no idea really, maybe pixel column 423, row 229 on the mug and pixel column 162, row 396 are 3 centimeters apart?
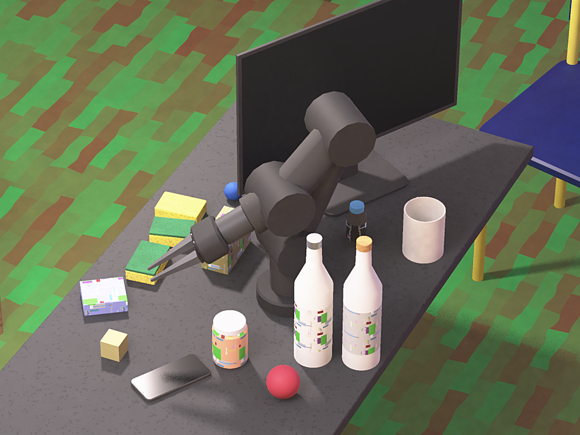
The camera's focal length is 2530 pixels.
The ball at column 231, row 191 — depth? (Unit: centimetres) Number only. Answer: 543
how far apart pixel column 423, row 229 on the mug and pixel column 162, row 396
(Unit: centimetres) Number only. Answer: 68
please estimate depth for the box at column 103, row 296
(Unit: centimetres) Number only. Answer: 516
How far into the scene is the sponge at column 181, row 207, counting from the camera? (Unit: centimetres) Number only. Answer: 538
